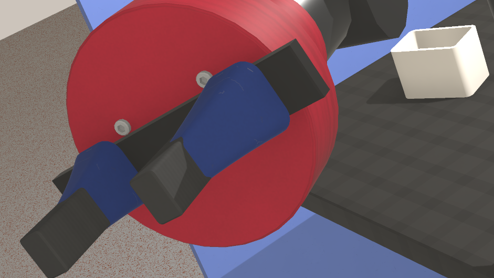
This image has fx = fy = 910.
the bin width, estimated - 10.5 cm.
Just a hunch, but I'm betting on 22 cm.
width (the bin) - 10.5 cm.
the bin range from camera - 105.9 cm.
